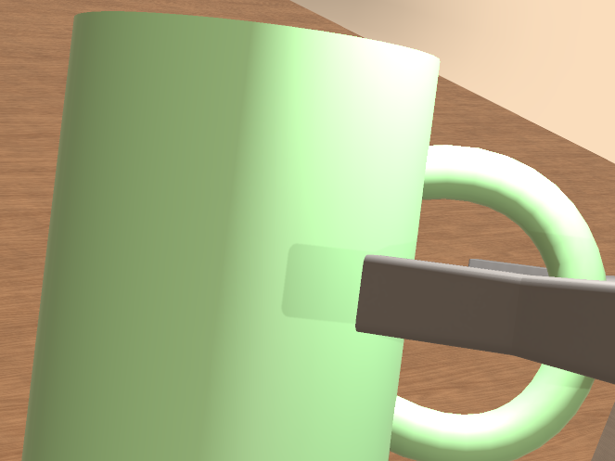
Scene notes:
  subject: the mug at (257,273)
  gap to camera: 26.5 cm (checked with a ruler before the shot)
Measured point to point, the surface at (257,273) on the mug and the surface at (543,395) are 5.7 cm apart.
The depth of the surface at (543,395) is 29.1 cm.
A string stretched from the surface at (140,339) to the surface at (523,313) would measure 6.1 cm.
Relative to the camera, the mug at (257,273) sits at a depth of 26.5 cm.
